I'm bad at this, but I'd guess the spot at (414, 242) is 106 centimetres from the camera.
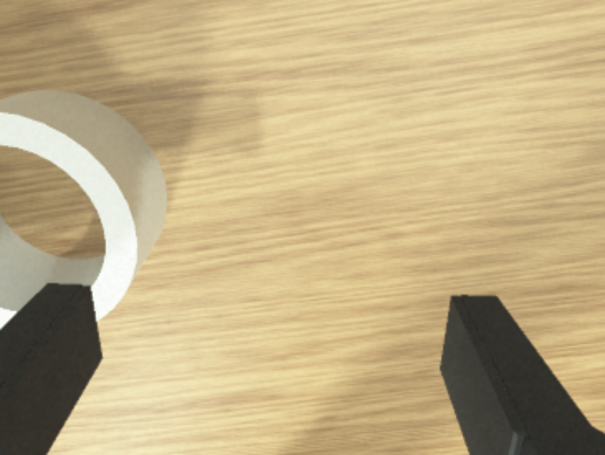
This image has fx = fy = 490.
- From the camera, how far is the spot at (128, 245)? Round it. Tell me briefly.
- About 20 centimetres.
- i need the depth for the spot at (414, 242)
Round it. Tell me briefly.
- Somewhere near 25 centimetres.
